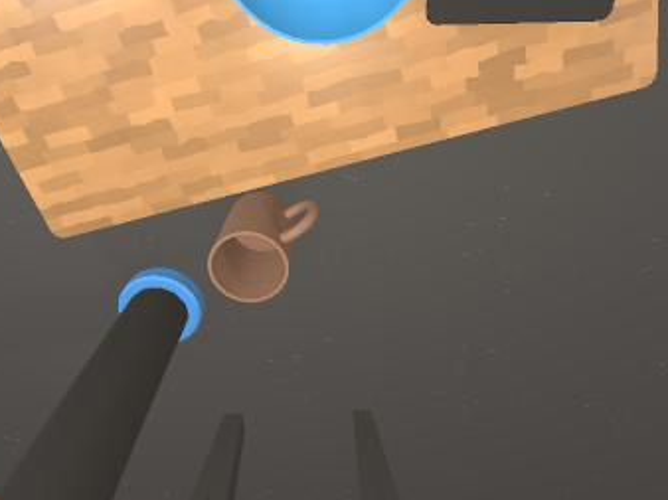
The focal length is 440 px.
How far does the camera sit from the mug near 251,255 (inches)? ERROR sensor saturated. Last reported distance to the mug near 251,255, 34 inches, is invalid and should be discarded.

Approx. 18.1 inches

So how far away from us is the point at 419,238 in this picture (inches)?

Approx. 18.8 inches

